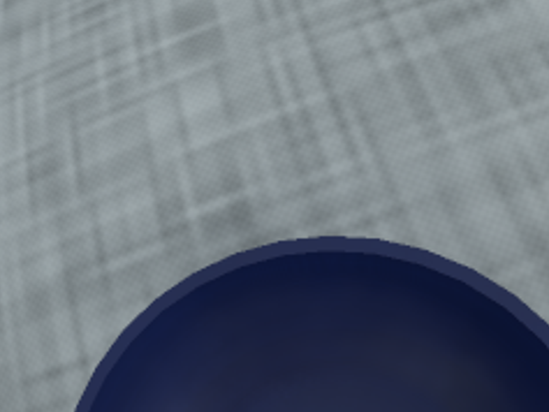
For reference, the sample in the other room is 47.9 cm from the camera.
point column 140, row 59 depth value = 19 cm
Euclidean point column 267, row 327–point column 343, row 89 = 6.7 cm
